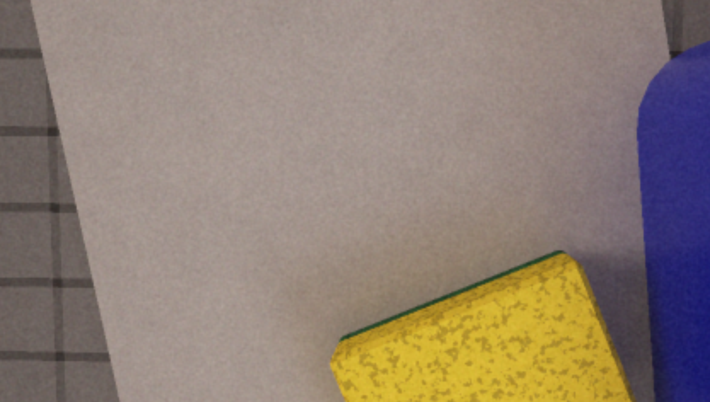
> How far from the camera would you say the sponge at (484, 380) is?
197 mm
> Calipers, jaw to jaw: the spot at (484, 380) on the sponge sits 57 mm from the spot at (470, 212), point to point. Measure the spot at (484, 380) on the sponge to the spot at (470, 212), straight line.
57 mm
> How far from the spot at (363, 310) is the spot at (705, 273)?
112 mm
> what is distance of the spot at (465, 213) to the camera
219 mm
